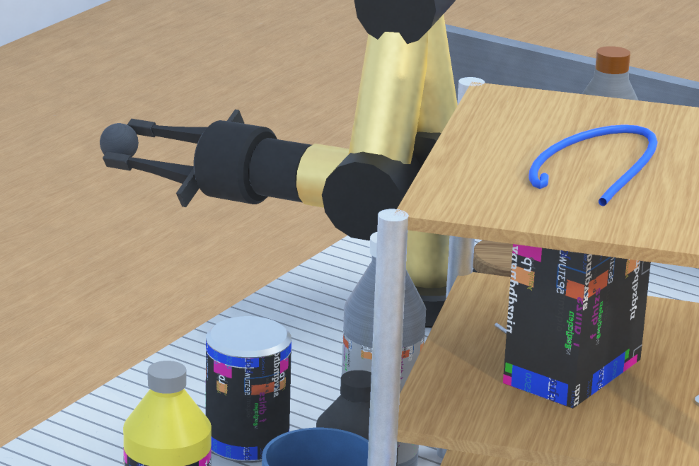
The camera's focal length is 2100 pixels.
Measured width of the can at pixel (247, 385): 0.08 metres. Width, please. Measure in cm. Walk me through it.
Real span ≈ 8.0 cm (given)
So the width is 8.0 cm.
